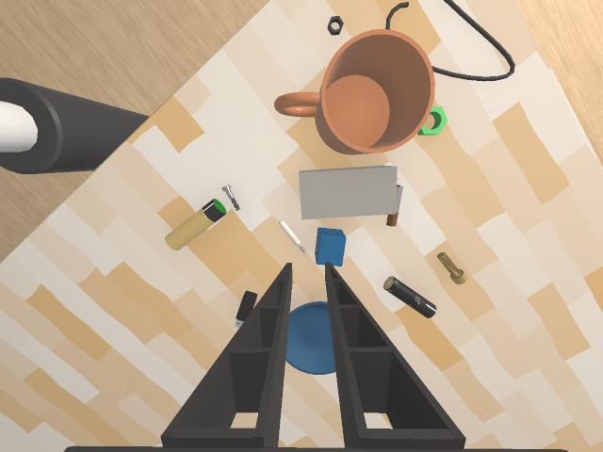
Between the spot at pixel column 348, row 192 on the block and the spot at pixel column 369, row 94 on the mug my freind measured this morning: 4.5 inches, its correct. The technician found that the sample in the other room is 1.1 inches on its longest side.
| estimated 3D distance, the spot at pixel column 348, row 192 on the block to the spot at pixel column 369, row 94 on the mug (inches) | 4.5 |
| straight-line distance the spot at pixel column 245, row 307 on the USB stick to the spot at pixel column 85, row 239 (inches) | 8.7 |
